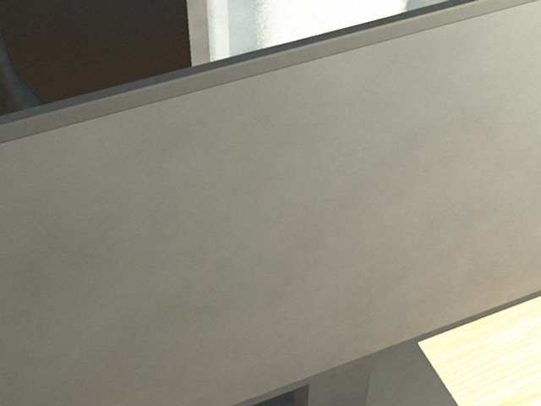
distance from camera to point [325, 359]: 64.1 centimeters
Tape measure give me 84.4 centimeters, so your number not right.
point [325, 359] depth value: 84.4 centimeters
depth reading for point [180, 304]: 69.3 centimeters
